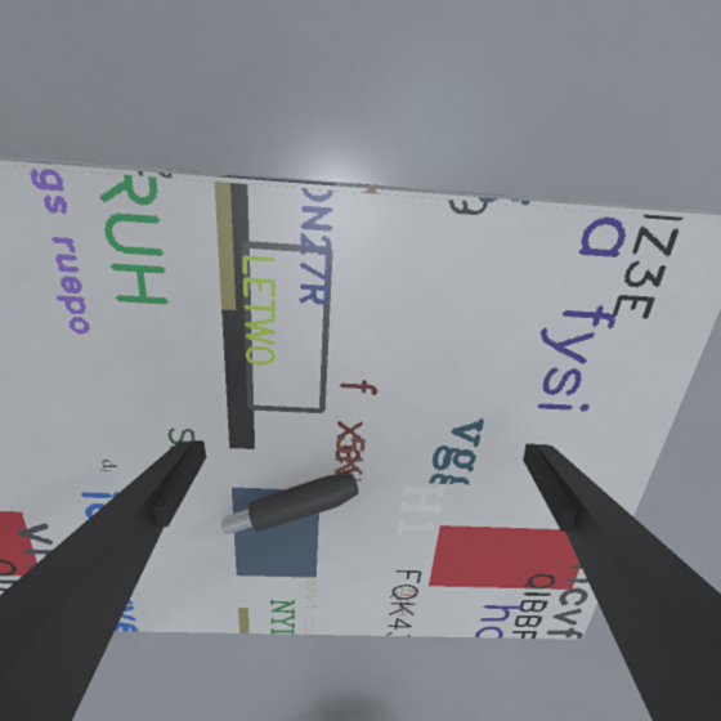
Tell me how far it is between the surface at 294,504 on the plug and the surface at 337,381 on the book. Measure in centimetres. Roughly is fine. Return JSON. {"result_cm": 4}
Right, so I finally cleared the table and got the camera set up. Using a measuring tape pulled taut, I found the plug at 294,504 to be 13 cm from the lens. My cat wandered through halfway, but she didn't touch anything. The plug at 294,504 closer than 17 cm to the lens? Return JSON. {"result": true}
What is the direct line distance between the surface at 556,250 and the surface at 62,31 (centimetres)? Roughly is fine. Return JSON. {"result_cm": 13}
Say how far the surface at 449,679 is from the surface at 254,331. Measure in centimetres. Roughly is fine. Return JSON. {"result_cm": 21}
